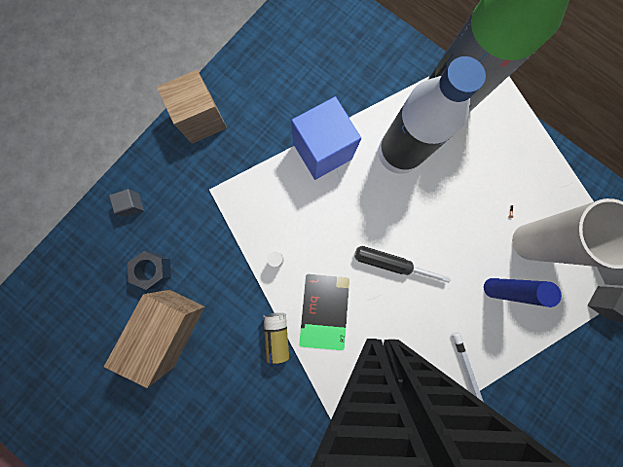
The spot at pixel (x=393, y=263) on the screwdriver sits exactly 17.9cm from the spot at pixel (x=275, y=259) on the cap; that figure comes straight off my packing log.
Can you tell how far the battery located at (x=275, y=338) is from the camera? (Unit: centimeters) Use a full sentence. Relative to the camera, the battery located at (x=275, y=338) sits at a depth of 39.1cm.
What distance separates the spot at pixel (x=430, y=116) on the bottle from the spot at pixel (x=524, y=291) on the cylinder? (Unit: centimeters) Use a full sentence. Between the spot at pixel (x=430, y=116) on the bottle and the spot at pixel (x=524, y=291) on the cylinder, the distance is 26cm.
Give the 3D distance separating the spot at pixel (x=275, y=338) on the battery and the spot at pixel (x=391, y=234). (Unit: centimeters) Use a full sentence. The straight-line distance between the spot at pixel (x=275, y=338) on the battery and the spot at pixel (x=391, y=234) is 24.1cm.
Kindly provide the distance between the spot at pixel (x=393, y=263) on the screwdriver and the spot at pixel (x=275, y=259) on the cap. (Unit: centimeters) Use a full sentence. The 3D distance between the spot at pixel (x=393, y=263) on the screwdriver and the spot at pixel (x=275, y=259) on the cap comes to 17.9cm.
